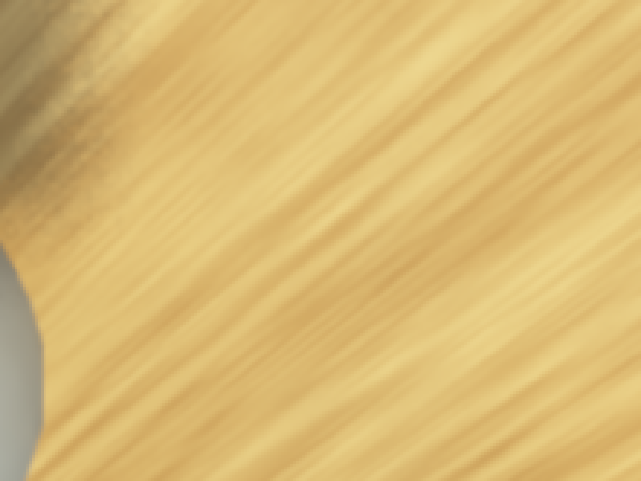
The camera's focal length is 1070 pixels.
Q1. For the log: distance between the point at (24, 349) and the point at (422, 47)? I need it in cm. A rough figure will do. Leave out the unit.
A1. 4

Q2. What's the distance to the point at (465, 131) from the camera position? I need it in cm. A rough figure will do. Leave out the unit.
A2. 10

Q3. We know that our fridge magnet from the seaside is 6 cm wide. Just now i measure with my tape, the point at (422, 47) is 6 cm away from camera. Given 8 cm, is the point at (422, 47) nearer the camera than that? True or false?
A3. true

